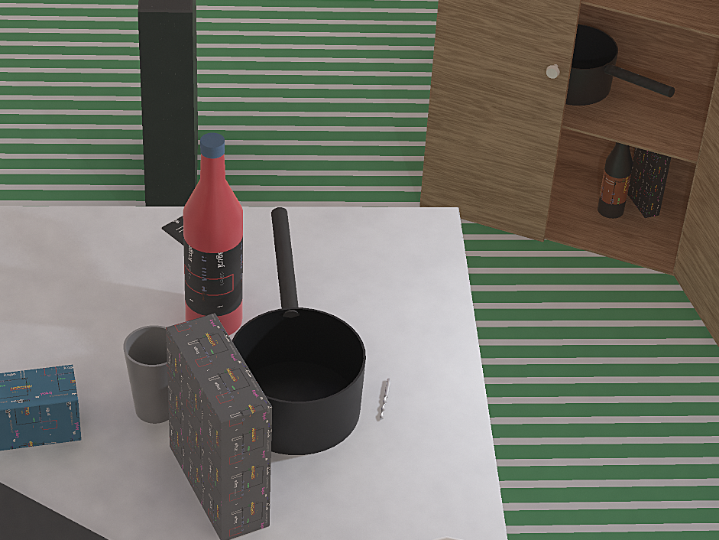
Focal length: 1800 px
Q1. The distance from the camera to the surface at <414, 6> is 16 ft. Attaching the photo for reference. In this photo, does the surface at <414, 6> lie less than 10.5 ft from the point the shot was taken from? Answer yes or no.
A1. No

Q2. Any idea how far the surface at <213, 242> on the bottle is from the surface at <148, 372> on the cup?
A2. 0.7 ft

